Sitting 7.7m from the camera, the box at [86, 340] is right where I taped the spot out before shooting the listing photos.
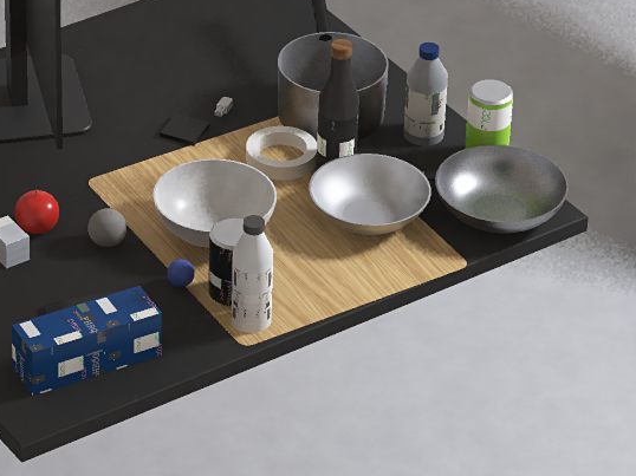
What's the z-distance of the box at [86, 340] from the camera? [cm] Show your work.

Depth = 770.0 cm (given)
No estimate is needed, so the answer is 770.0 cm.
